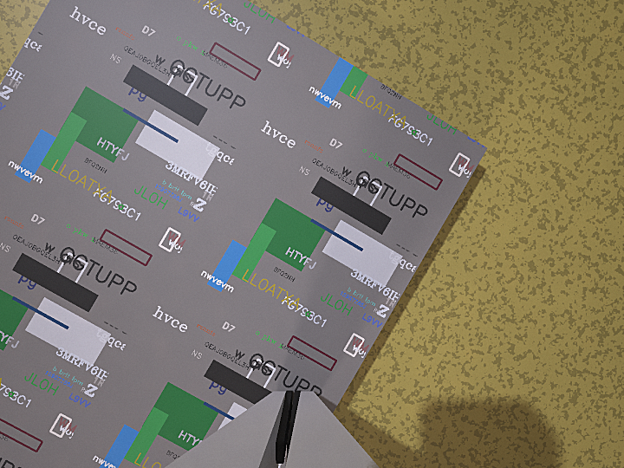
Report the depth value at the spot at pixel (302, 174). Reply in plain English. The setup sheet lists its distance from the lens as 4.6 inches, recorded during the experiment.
That's given as 4.6 inches.
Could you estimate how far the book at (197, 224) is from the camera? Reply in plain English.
The camera is 4.6 inches from the book at (197, 224).
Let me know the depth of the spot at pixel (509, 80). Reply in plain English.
That's 5.1 inches.
